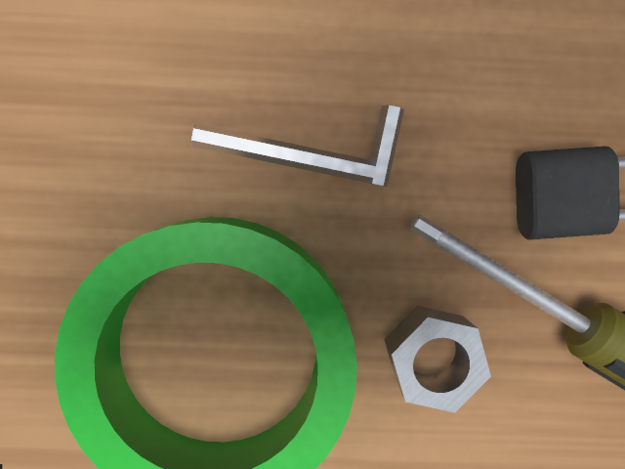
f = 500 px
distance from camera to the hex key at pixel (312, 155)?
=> approx. 18.1 cm
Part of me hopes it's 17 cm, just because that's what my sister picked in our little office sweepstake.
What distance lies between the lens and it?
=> approx. 18.1 cm
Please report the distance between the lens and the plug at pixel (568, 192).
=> approx. 17.6 cm
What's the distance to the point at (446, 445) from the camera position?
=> approx. 20.2 cm
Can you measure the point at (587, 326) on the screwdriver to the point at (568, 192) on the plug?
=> approx. 4.9 cm
